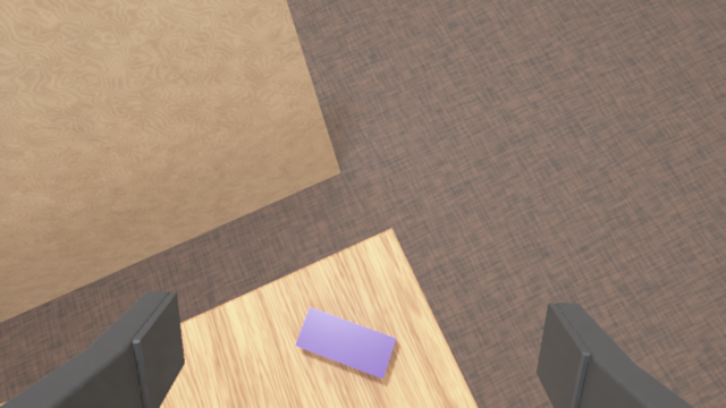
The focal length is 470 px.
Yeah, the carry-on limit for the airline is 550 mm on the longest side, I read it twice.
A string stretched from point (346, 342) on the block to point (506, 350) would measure 730 mm.
